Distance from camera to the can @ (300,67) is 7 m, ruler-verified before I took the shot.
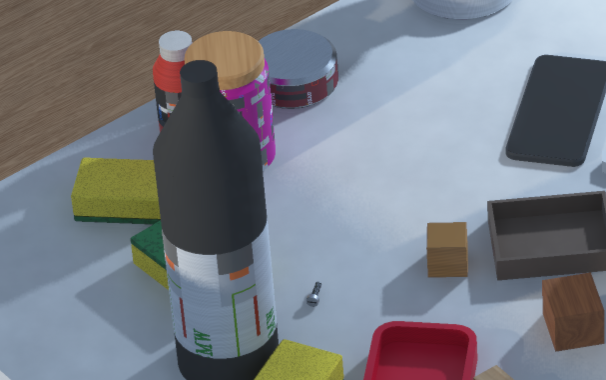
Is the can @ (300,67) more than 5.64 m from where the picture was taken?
yes
